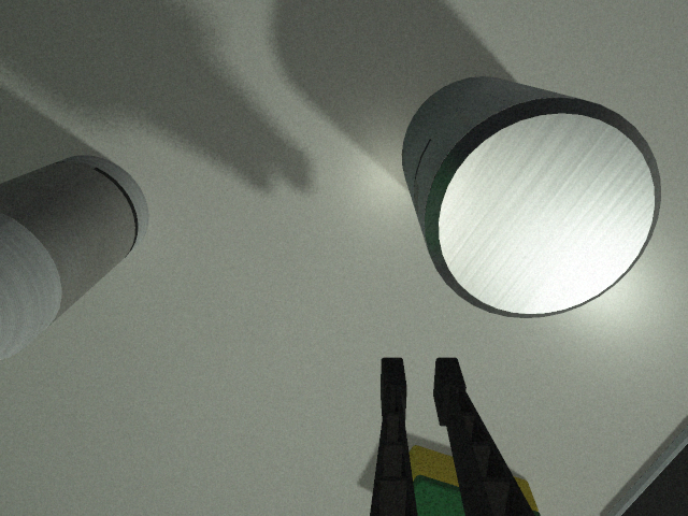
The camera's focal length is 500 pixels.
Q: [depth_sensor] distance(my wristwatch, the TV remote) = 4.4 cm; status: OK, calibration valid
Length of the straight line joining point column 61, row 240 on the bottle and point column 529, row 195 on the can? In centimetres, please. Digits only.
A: 17.7
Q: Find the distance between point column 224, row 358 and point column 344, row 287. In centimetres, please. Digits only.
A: 9.1
